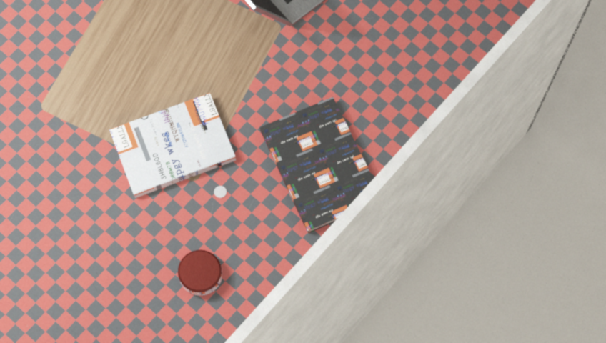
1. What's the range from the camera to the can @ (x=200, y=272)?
8 ft.
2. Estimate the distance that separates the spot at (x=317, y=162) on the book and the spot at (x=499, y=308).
3.1 ft.
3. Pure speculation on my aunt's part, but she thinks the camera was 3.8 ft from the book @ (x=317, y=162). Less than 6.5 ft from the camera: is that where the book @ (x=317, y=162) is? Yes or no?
No.
